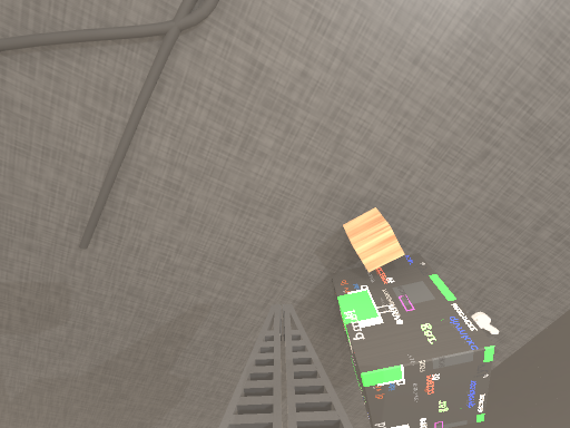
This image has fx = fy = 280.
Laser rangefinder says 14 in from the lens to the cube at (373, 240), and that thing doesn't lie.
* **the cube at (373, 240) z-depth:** 14 in
